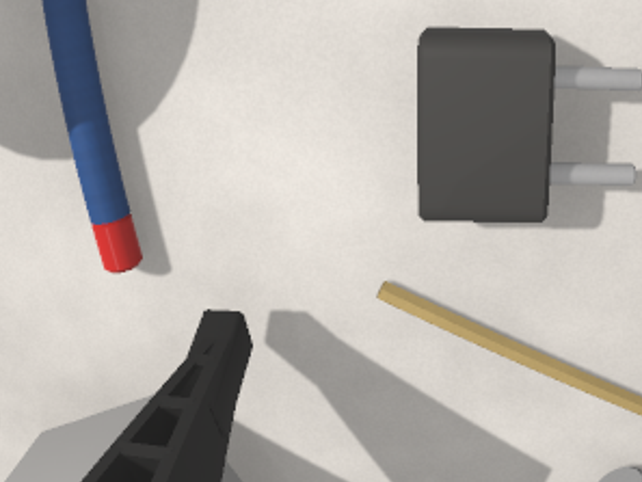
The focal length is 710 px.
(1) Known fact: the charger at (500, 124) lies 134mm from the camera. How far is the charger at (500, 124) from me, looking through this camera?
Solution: 134mm
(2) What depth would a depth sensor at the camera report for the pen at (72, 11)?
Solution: 153mm
